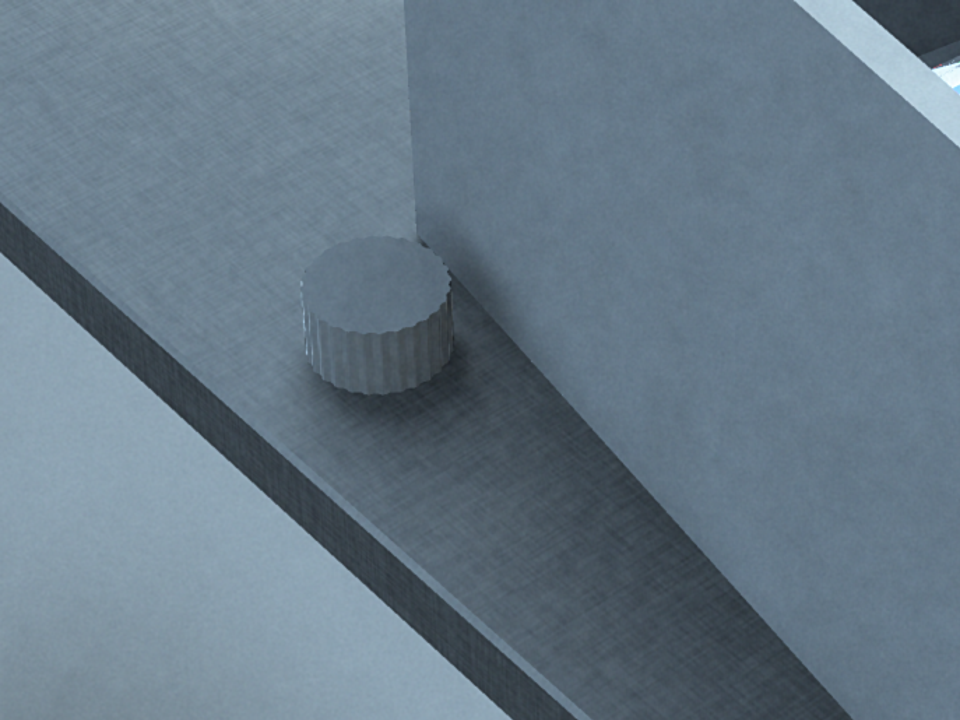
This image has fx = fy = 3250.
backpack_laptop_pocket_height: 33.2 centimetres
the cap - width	4.6 centimetres.
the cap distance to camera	100.5 centimetres.
